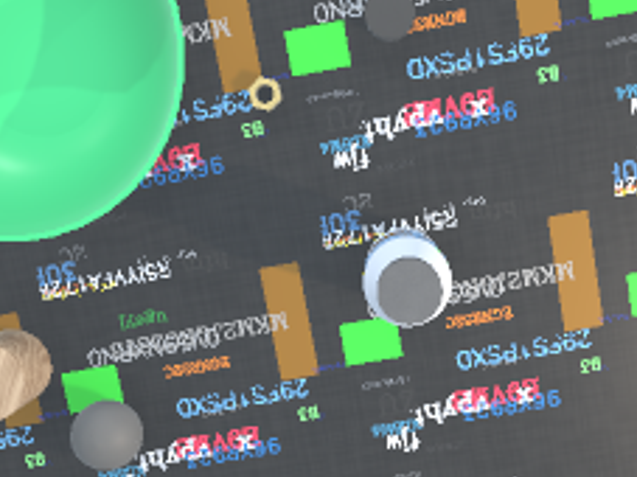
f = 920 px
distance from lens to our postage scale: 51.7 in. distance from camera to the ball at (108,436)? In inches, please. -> about 19.8 in
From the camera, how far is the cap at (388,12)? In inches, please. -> about 19.7 in
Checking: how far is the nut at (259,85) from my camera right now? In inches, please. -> about 20.2 in
